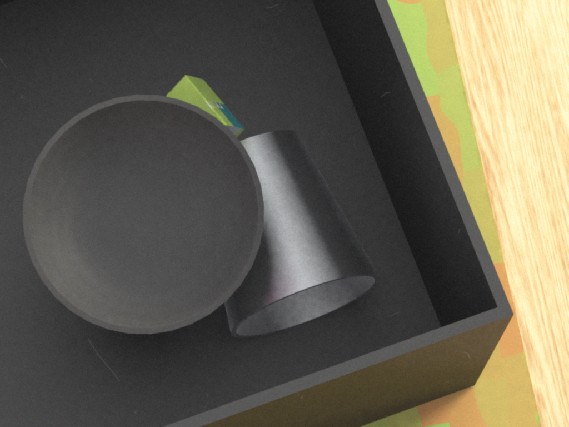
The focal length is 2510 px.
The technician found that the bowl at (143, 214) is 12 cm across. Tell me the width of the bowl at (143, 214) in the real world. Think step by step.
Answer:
Real size = 12.0 cm, as given
No estimate is needed, so the answer is 12.0 cm.
